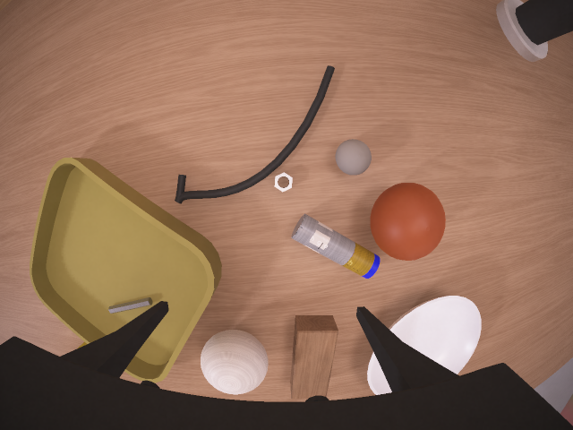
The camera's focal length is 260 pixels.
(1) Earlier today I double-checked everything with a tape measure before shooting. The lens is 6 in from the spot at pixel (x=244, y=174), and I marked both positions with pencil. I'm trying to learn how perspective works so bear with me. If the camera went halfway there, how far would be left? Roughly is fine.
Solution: 3 in
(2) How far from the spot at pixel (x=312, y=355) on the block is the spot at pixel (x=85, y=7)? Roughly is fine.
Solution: approx. 13 in
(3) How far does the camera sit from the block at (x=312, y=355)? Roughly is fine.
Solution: approx. 6 in
